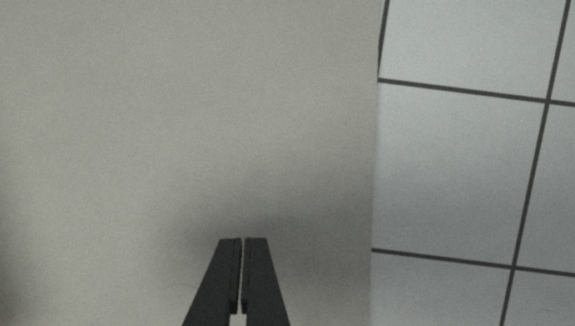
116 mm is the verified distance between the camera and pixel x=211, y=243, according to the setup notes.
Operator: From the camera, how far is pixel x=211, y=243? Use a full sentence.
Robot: Measured from the camera, pixel x=211, y=243 is 116 mm away.
